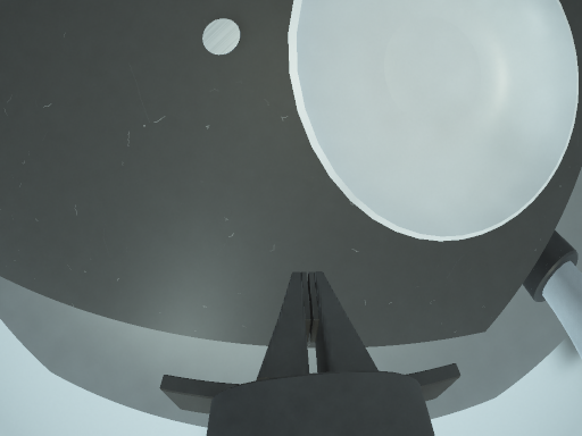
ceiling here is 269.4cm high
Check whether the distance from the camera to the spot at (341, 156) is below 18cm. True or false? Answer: True
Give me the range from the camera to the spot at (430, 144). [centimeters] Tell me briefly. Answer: The distance from the camera to the spot at (430, 144) is 14.2cm.
